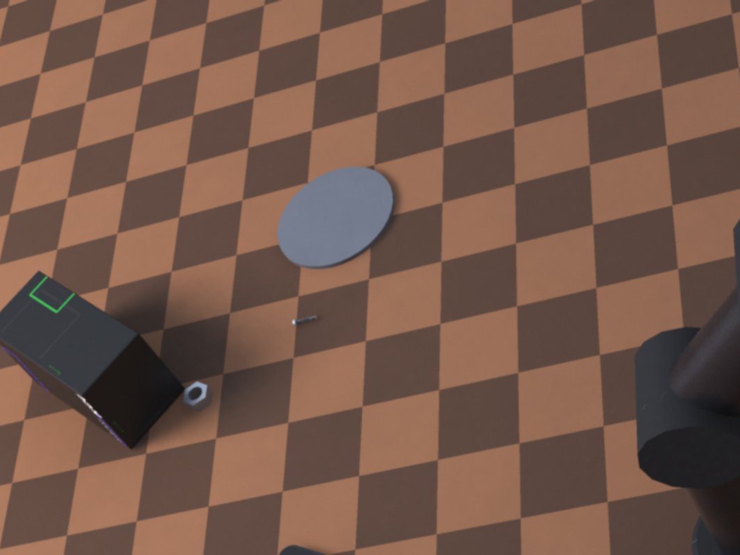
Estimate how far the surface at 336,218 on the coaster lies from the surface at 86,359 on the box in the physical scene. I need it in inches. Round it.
9 in.
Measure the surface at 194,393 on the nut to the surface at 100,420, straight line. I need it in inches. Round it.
3 in.
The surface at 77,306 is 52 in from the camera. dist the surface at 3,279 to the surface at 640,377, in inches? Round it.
28 in.
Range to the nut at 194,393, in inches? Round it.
52 in.
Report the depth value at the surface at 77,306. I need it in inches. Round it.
52 in.
